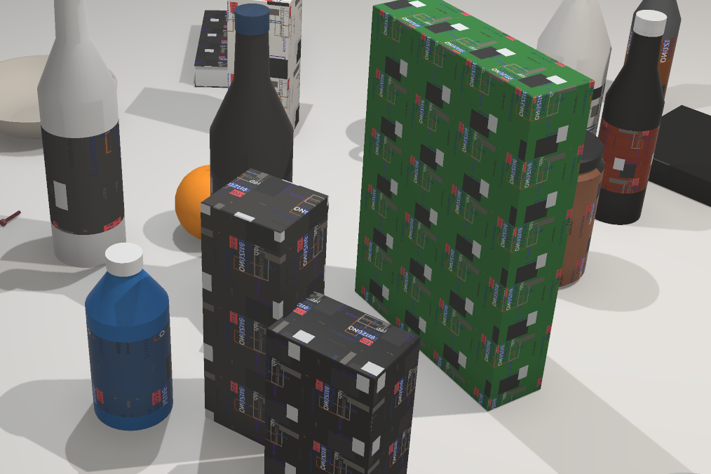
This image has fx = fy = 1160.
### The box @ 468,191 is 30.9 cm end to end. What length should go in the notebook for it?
30.9 cm

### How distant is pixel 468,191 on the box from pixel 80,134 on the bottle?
38.1 cm

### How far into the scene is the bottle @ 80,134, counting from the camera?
110.9 cm

